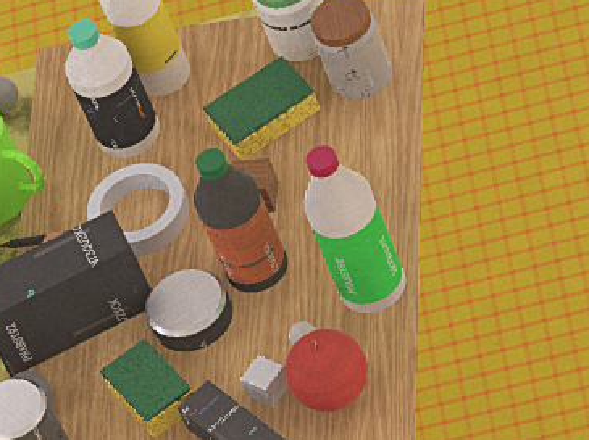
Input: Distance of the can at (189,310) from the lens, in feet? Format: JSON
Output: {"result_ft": 13.5}
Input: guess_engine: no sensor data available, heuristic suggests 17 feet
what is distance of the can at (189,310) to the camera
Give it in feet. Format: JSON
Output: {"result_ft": 13.5}
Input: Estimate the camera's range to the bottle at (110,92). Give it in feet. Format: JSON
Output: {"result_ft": 13.9}
